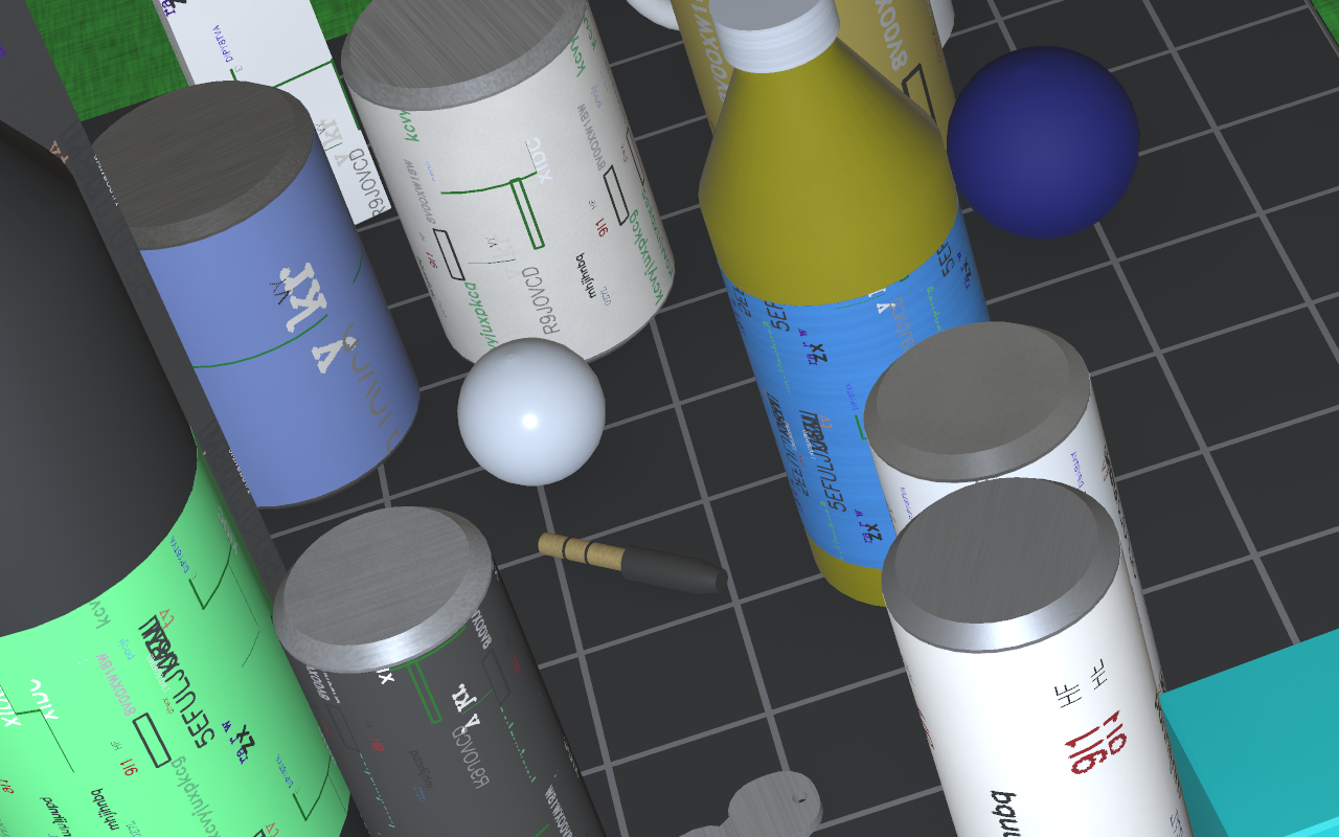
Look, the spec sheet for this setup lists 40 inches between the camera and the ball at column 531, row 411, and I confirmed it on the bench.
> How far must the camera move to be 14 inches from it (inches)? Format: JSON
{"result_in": 26}
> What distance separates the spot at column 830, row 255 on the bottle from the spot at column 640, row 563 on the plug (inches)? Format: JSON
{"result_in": 5.6}
